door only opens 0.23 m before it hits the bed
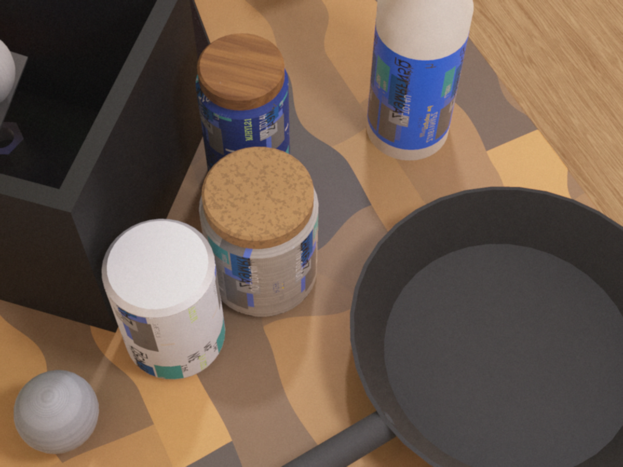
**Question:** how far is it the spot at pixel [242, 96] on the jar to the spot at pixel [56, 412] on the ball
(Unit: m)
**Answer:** 0.247

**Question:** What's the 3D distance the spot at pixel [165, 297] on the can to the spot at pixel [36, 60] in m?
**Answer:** 0.283

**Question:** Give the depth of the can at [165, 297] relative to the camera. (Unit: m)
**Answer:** 0.646

